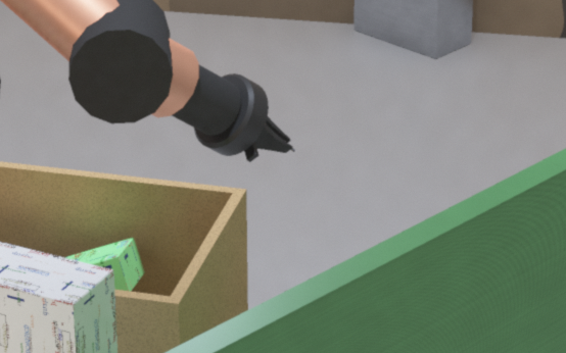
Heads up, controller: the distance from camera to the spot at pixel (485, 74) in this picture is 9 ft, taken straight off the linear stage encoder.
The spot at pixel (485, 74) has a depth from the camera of 9 ft.
